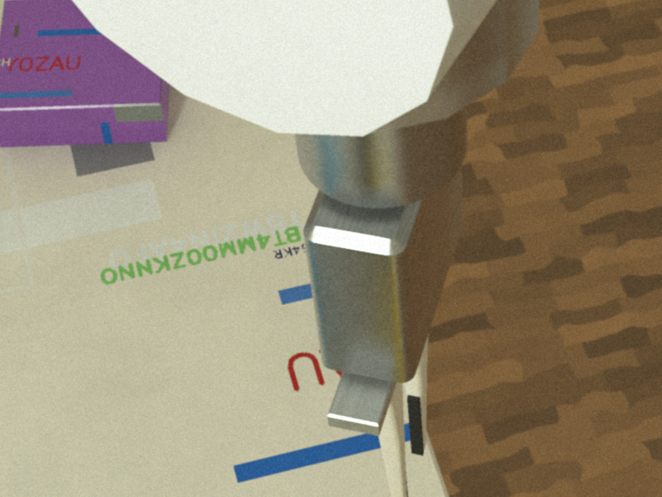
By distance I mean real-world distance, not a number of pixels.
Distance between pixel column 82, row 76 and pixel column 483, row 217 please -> 119.6 centimetres
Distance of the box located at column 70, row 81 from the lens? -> 85.6 centimetres
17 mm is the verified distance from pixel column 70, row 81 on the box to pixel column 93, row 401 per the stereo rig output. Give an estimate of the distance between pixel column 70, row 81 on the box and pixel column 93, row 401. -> That 17 mm doesn't fit this picture. I'd estimate 17.2 centimetres.
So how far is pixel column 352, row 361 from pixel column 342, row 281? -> 3.6 centimetres
